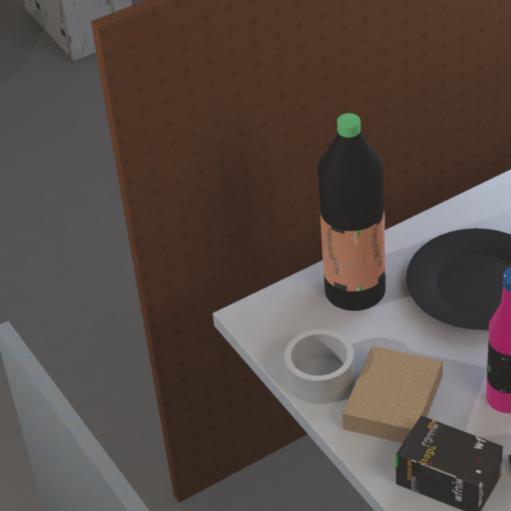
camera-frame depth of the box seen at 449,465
~2 m

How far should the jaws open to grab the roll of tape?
~0.09 m

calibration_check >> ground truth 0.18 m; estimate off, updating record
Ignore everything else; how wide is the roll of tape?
0.18 m

